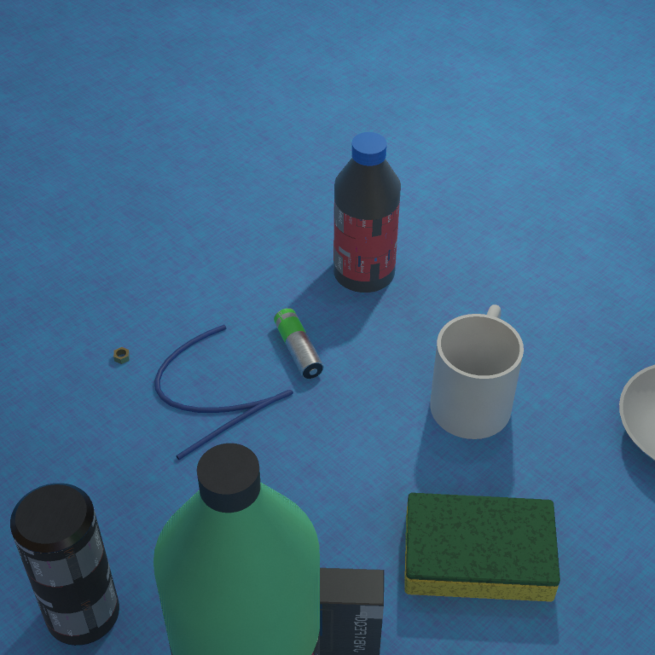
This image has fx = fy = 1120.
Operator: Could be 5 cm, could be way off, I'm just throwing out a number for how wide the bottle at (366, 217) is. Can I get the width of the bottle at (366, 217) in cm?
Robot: about 5.7 cm
